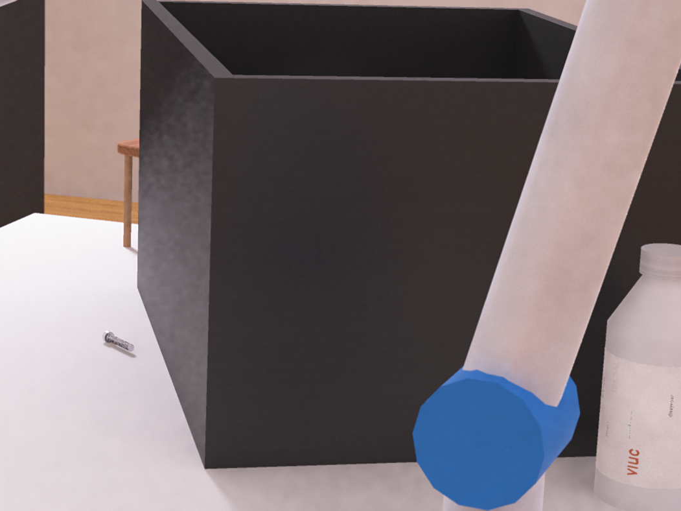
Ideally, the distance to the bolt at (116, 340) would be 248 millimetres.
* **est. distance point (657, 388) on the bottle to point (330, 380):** 182 millimetres.
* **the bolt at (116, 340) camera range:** 1228 millimetres.
